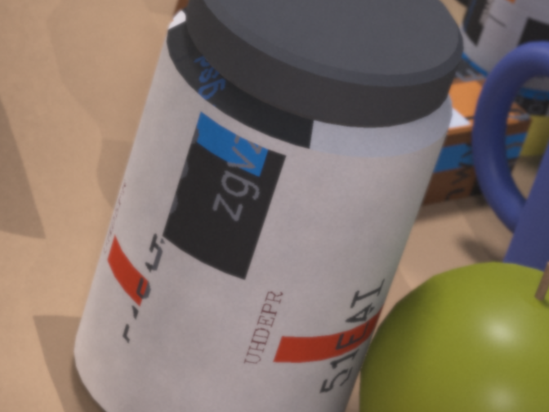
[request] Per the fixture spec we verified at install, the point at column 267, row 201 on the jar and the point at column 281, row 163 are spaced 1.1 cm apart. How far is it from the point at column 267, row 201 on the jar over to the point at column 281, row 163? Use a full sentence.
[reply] Between the point at column 267, row 201 on the jar and the point at column 281, row 163, the distance is 1.1 cm.
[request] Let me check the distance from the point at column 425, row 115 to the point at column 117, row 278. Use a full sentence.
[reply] The vector from the point at column 425, row 115 to the point at column 117, row 278 has a length of 8.9 cm.
